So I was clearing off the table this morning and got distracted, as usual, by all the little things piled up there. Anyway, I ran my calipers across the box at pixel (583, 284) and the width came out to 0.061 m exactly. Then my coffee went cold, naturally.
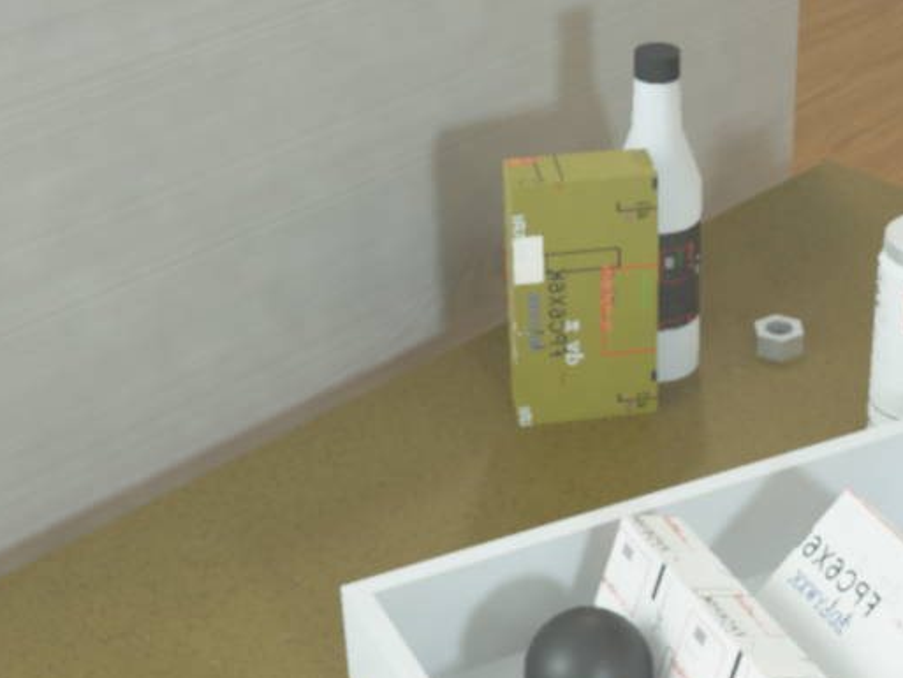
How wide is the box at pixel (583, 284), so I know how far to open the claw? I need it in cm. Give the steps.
True span ≈ 6.1 cm (as stated)
No estimate is needed, so the answer is 6.1 cm.
